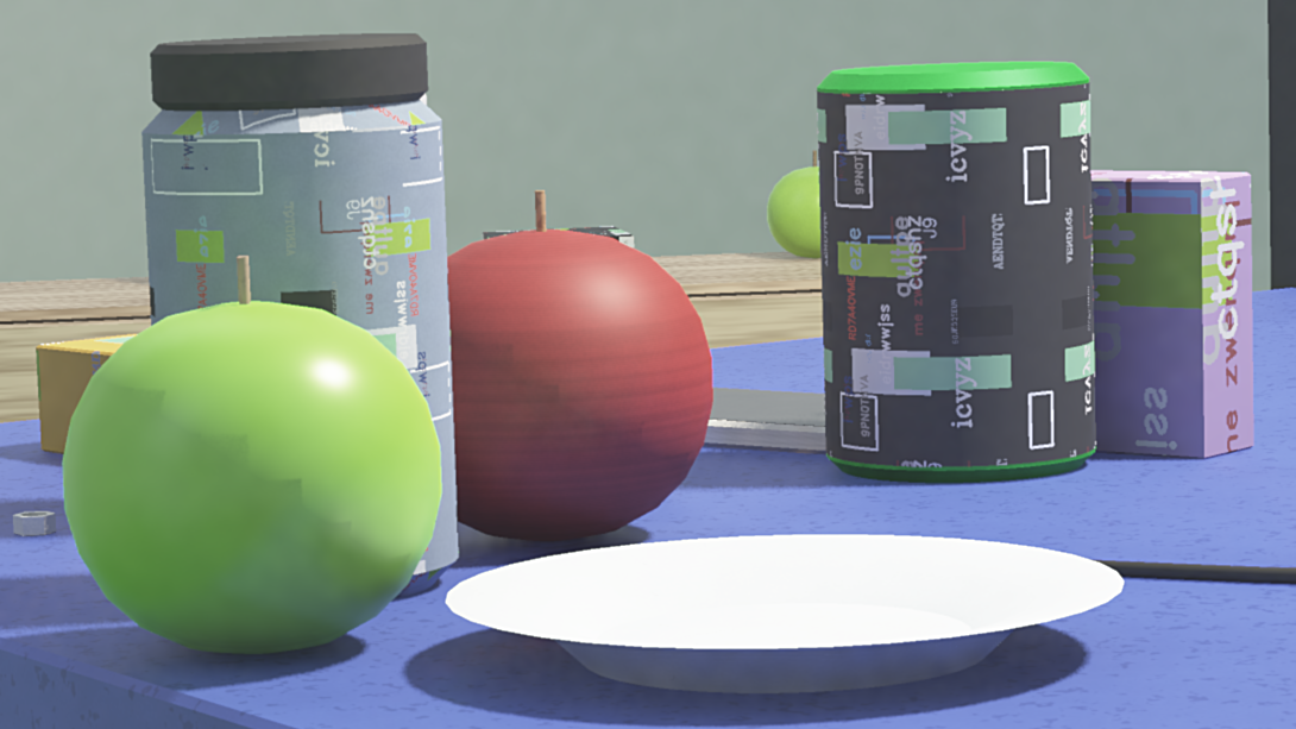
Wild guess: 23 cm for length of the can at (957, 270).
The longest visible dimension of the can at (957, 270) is 11 cm.
